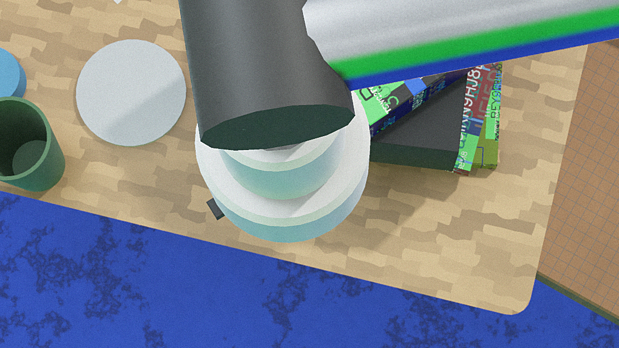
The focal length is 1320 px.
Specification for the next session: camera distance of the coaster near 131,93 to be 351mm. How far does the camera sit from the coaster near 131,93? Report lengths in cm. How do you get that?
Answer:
Actual size: about 9.1 cm
Edges: (76, 93), (186, 93)
Size in the image = 186 - 76 = 110 px
Depth = focal length * actual size / size in the image = 1320 * 9.1 / 110 = 109.2 cm
